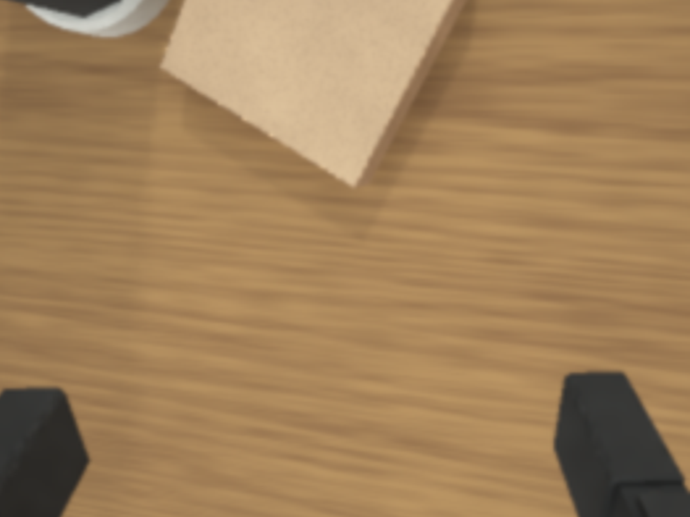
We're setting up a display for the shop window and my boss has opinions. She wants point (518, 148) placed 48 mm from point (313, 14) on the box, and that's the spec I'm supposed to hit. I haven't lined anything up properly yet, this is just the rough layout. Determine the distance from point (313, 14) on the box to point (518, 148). 101 mm
